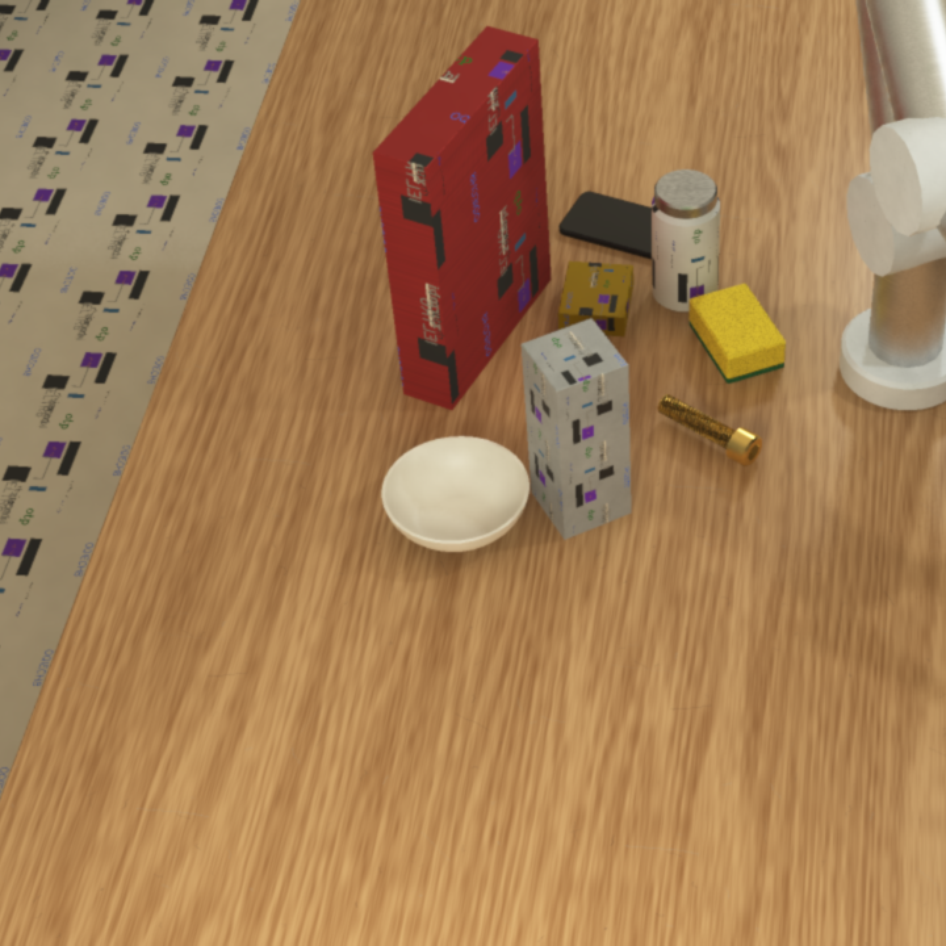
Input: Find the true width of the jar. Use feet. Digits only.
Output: 0.2
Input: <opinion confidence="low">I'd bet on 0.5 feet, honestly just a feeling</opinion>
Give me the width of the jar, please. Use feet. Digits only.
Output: 0.2
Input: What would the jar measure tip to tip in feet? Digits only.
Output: 0.5
